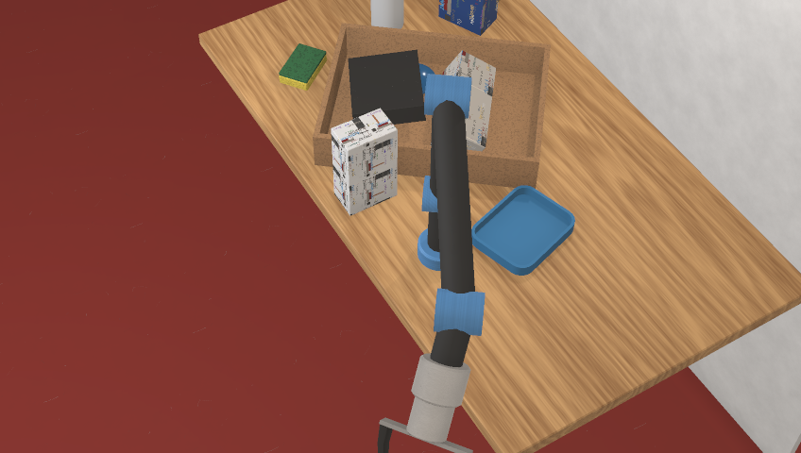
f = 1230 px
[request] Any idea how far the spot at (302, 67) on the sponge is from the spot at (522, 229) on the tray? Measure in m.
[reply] 0.55
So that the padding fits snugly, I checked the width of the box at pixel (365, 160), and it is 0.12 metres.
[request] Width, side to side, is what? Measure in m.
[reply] 0.12
